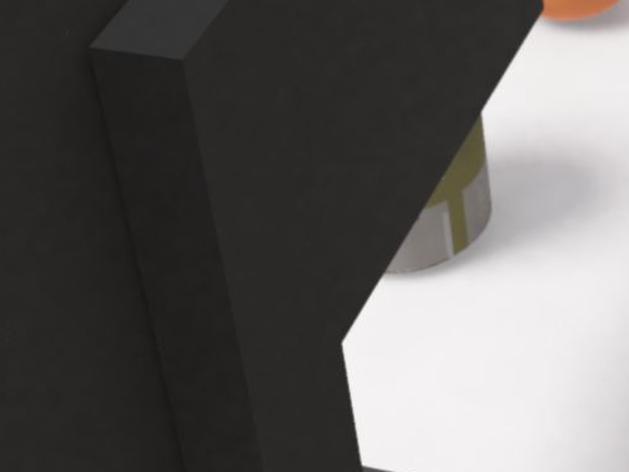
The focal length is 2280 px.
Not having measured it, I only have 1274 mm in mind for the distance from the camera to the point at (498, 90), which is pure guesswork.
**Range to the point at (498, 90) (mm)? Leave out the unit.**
999

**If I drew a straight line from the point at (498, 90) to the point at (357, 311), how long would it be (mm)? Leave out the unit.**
287

